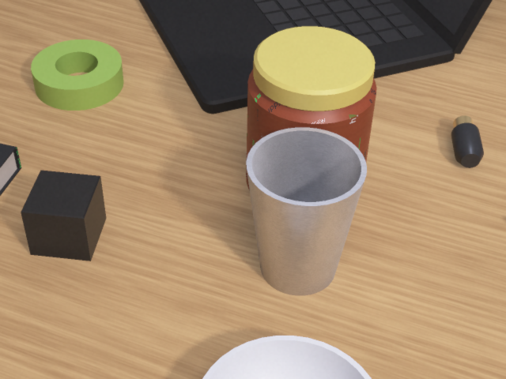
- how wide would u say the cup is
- 5.8 cm.
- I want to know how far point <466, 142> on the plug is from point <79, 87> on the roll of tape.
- 27.8 cm.
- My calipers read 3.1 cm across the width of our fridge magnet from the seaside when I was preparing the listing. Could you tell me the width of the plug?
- 1.9 cm.
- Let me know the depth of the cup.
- 44.9 cm.
